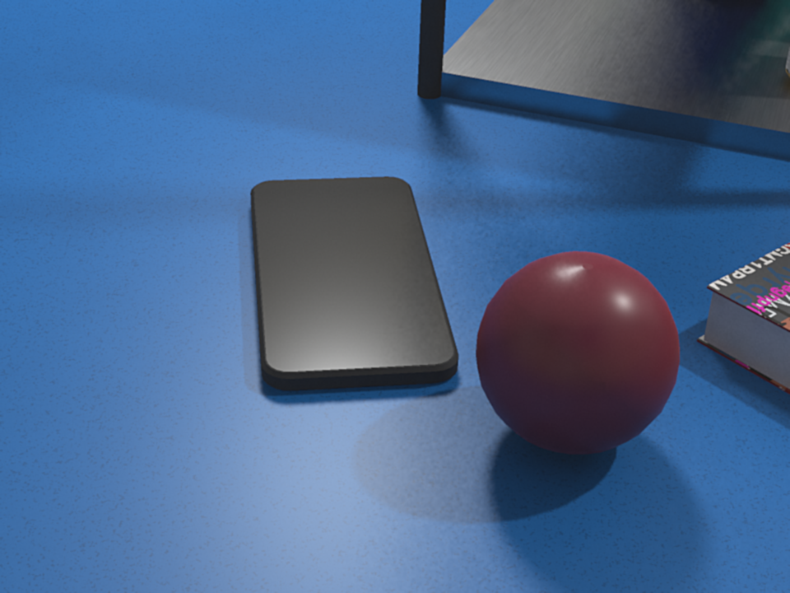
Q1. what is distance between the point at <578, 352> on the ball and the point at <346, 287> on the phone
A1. 13.4 cm

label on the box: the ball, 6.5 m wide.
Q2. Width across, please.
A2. About 6.5 cm, going by the photo. Is 6.5 m a typo?

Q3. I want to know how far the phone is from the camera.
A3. 50.2 cm

